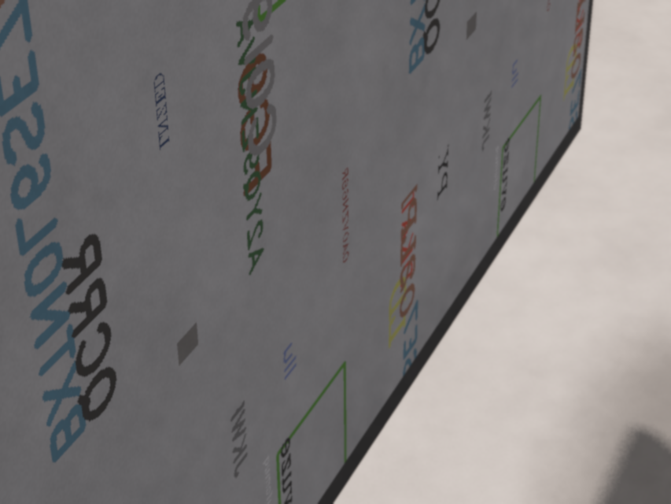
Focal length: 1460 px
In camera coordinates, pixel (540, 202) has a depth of 33 inches.
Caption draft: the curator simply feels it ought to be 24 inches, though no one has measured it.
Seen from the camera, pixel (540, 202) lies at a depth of 33 inches.
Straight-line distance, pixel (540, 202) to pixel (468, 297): 12 inches.
